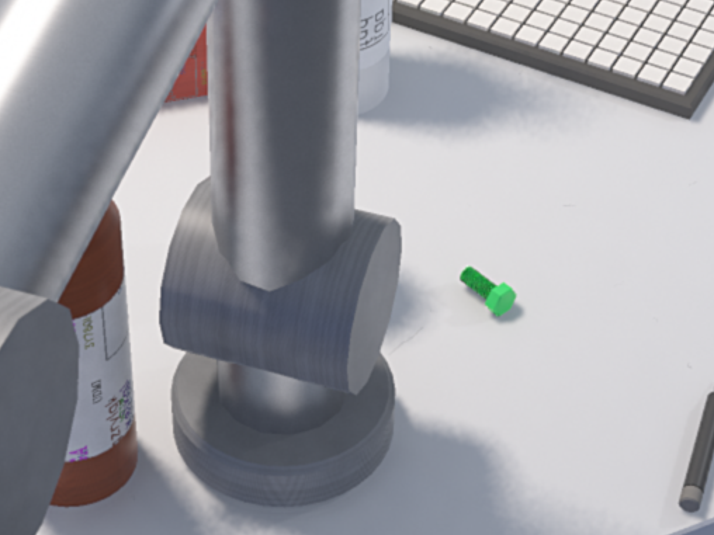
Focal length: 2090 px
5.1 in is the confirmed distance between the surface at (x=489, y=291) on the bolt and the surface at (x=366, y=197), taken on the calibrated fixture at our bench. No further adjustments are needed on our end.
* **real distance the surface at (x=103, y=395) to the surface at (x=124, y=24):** 17.1 in
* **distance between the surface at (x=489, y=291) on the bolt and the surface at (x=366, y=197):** 5.1 in
